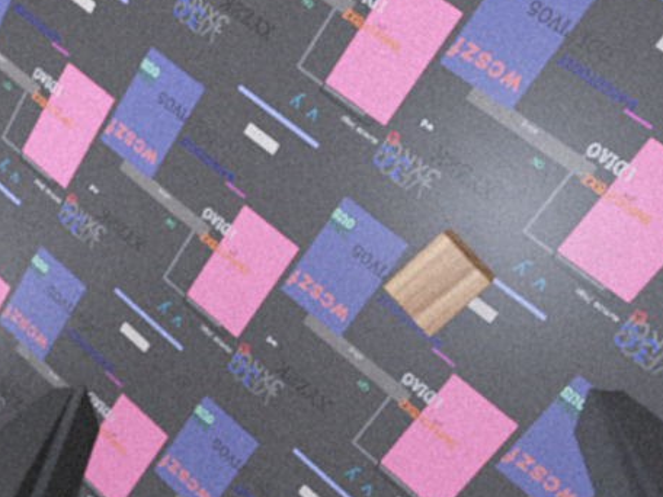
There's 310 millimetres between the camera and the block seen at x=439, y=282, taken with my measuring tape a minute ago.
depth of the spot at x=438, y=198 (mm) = 336
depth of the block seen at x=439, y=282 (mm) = 310
